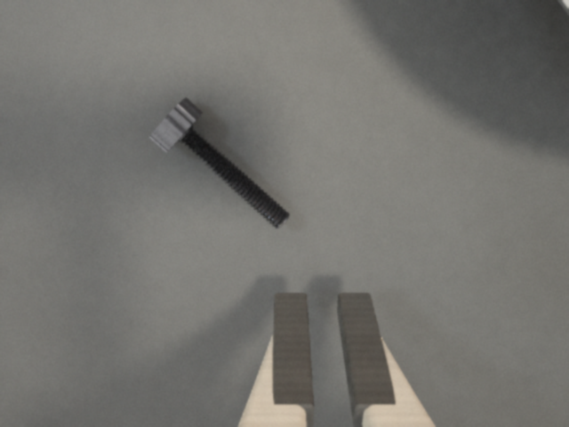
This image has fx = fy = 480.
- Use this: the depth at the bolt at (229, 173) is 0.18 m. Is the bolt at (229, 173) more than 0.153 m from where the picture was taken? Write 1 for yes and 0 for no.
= 1
